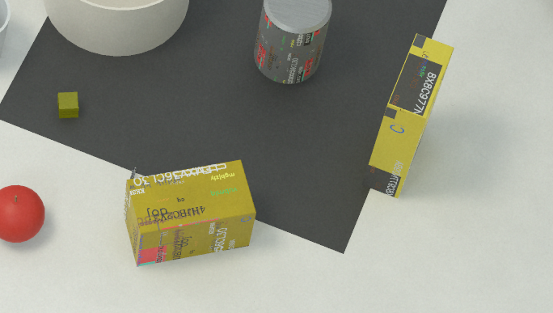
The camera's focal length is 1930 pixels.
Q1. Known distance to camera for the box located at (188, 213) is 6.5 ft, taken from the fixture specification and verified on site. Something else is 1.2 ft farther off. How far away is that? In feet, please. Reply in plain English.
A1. It works out to 7.7 ft.

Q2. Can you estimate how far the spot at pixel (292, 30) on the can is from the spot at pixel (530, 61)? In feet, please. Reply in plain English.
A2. The distance from the spot at pixel (292, 30) on the can to the spot at pixel (530, 61) is 1 ft.

